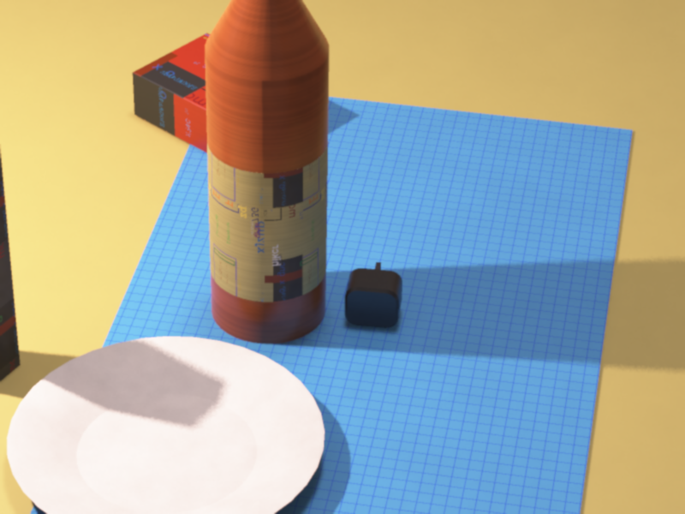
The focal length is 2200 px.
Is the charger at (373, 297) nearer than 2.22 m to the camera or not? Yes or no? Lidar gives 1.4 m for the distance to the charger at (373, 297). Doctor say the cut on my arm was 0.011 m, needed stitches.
yes
